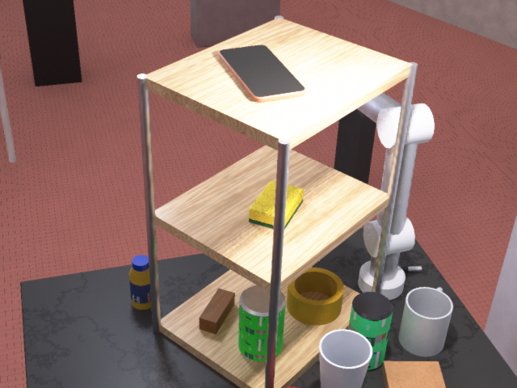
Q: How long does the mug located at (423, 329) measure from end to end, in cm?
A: Roughly 11.5 cm.
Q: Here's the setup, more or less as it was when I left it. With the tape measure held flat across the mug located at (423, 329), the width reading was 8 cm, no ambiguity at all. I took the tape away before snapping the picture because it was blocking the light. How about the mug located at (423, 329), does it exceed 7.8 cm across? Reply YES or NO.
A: YES.
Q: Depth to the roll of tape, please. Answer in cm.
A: Roughly 137.8 cm.
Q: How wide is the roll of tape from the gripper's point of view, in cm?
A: Roughly 9.9 cm.
